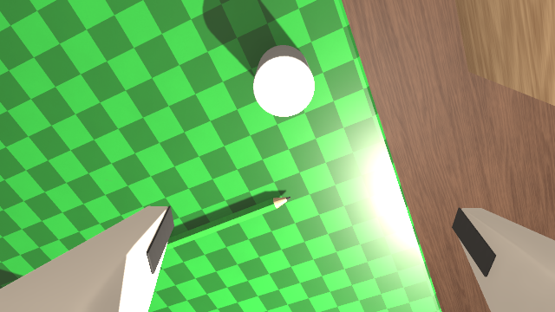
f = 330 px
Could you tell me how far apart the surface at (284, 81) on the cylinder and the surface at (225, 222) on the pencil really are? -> Roughly 13.4 cm in a straight line.
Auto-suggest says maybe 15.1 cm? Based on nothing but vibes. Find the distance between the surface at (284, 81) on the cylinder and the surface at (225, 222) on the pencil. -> 13.4 cm
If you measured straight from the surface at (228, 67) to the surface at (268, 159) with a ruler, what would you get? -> Close to 7.4 cm.
